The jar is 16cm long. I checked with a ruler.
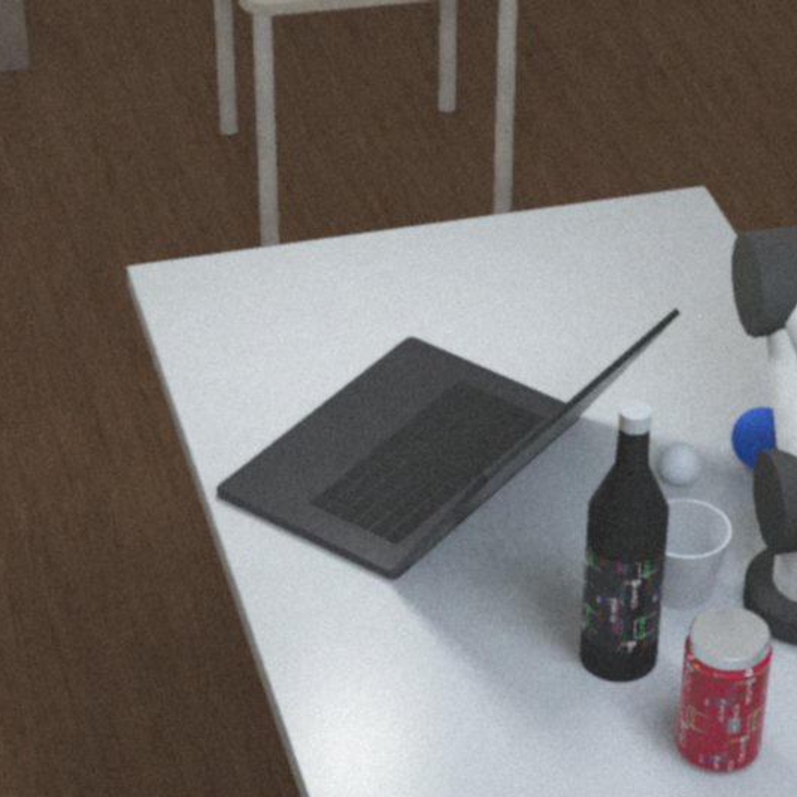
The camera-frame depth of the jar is 249cm.
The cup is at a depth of 278cm.
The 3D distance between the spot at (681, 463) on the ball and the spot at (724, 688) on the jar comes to 44cm.
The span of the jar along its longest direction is 16cm.
